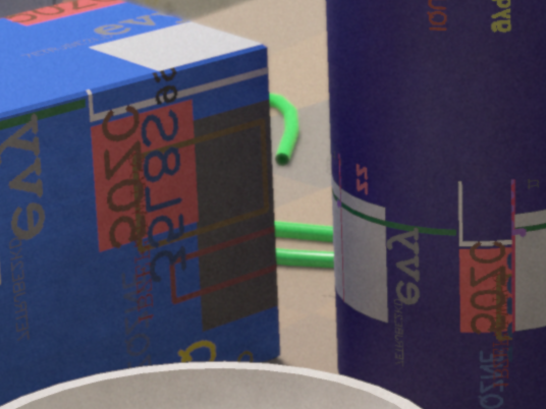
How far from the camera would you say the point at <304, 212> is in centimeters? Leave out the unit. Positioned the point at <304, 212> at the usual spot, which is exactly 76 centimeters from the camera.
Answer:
76
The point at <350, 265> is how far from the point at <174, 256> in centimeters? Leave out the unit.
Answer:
4.9
